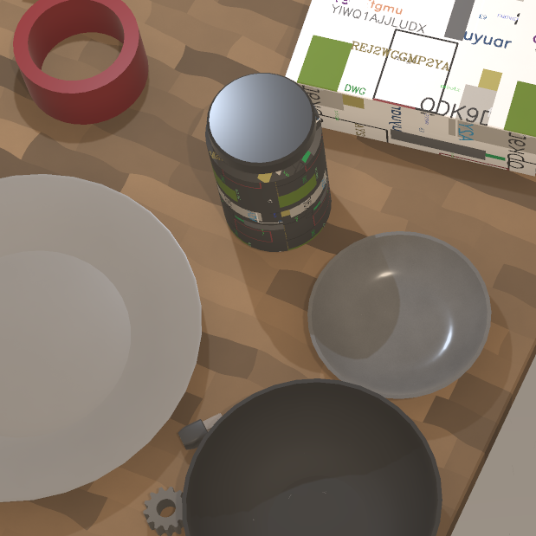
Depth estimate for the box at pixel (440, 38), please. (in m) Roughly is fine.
1.4

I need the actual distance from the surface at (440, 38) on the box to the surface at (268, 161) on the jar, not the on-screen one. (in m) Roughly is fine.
0.2

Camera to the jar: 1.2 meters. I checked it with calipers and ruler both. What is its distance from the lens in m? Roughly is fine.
1.2

